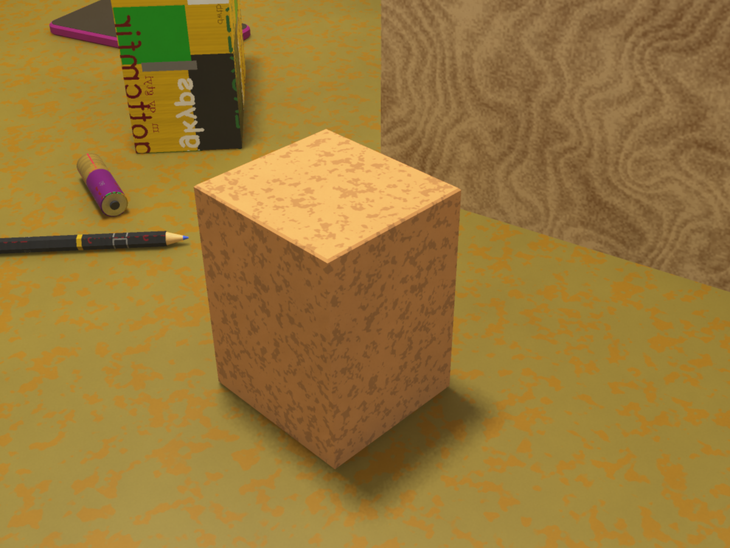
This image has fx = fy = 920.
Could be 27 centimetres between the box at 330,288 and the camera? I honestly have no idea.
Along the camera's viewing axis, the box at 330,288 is 29 centimetres out.
